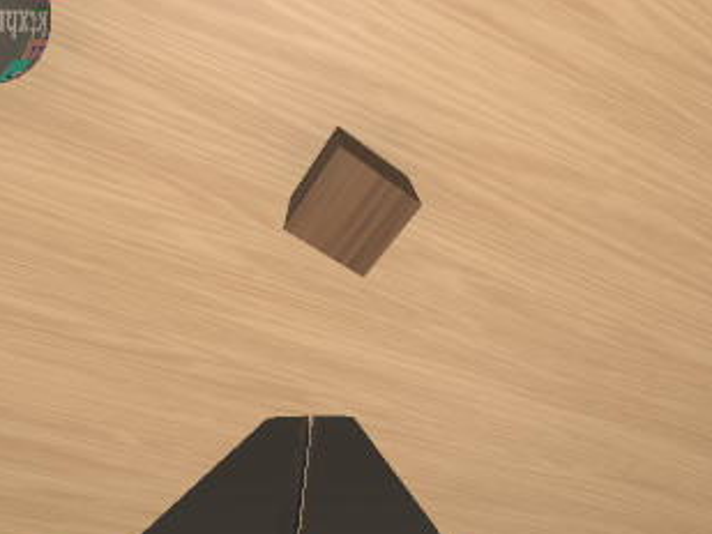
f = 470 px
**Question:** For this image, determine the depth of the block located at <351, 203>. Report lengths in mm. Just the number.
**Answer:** 181

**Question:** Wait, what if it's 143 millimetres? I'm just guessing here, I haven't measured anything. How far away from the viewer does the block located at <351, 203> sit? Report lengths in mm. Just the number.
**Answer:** 181

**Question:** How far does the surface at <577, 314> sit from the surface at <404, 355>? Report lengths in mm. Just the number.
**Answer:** 99

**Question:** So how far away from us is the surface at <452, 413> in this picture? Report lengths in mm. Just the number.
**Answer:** 286

